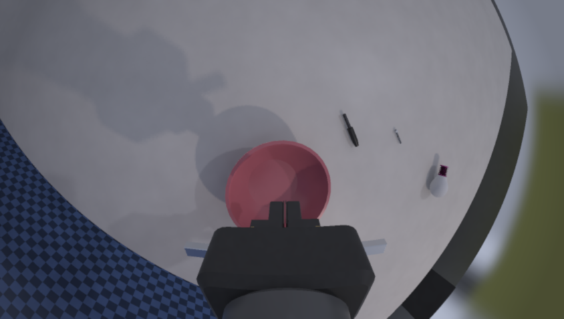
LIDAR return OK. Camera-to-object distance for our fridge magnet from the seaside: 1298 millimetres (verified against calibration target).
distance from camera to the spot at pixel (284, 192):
225 millimetres
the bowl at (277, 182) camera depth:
220 millimetres
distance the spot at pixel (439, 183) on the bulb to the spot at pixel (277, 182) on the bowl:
262 millimetres
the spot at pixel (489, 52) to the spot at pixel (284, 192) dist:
628 millimetres
